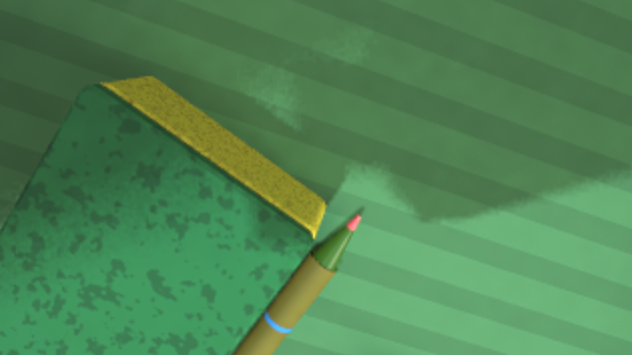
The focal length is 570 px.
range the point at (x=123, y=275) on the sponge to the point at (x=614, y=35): 15.2 centimetres.
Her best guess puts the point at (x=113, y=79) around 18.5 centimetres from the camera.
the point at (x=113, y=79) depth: 18.1 centimetres.
